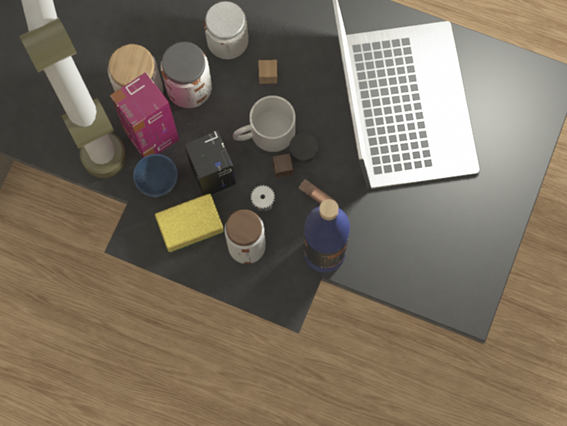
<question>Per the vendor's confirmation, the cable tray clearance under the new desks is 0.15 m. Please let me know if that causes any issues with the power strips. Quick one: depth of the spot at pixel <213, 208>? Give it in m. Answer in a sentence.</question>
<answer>The spot at pixel <213, 208> sits about 2.23 m away.</answer>
